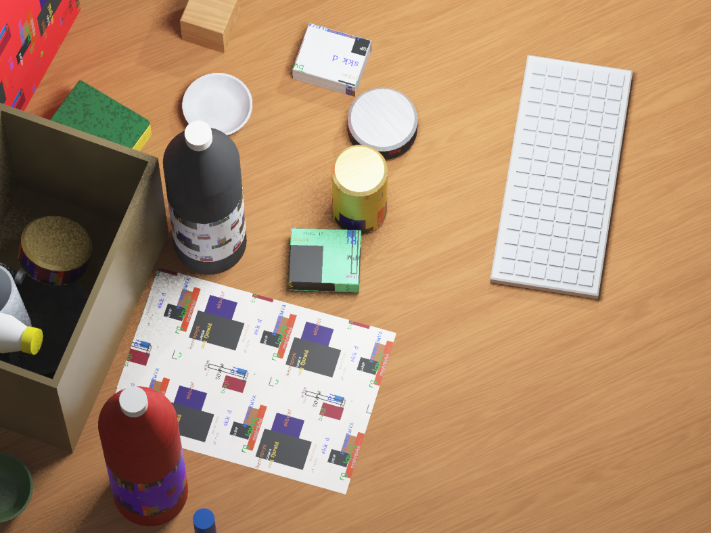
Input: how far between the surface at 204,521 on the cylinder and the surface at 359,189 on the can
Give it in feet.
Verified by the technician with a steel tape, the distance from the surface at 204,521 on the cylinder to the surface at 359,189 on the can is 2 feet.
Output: 2 feet
